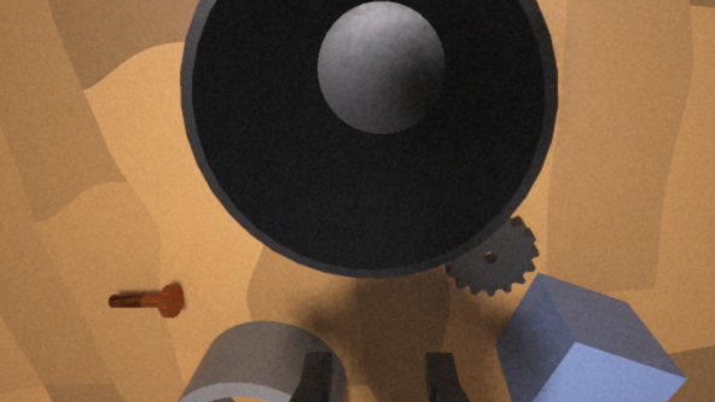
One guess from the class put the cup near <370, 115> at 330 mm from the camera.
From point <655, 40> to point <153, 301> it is 286 mm.
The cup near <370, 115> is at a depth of 201 mm.
